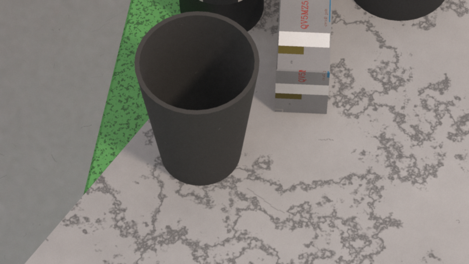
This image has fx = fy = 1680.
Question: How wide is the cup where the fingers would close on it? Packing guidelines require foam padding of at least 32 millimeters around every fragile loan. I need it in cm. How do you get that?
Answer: Depth ~ 103.5 cm
Opposite edges: (147, 113), (256, 80)
Size in pixels = sqrt((256 - 147)**2 + (113 - 80)**2) = 114 px
Physical size = depth * size in pixels / focal length = 103.5 * 114 / 1680 = 7.0 cm
